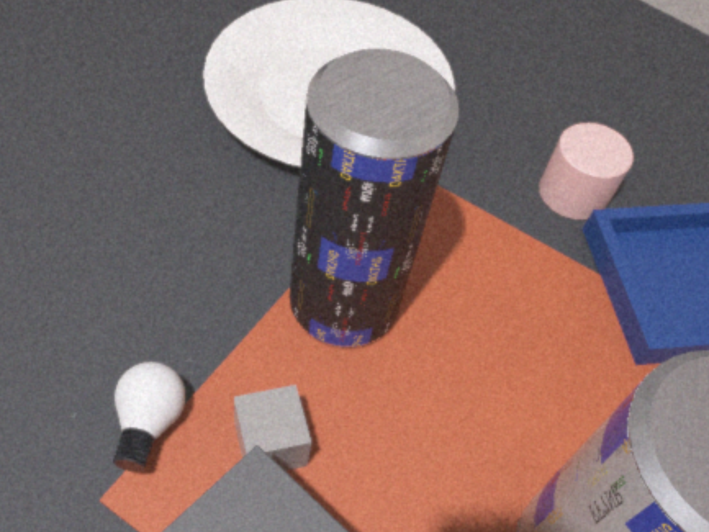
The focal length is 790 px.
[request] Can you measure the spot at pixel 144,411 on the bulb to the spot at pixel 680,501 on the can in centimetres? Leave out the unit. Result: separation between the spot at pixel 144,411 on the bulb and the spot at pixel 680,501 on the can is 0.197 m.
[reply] 19.7
